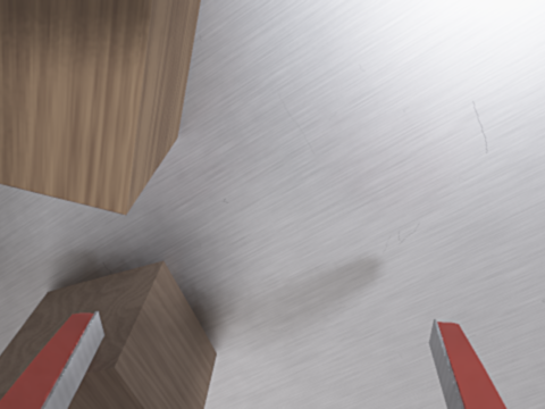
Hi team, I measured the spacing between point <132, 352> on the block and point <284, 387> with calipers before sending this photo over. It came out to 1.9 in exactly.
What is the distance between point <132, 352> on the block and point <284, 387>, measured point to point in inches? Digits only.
1.9

